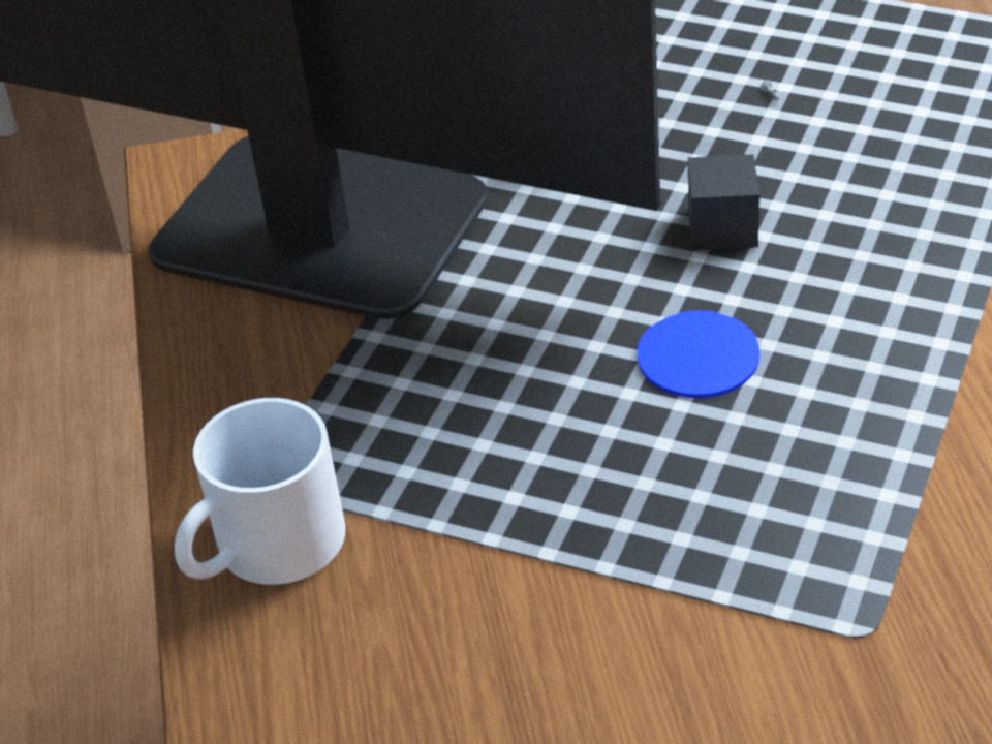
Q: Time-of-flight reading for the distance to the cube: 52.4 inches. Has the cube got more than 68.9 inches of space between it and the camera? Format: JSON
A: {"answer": false}
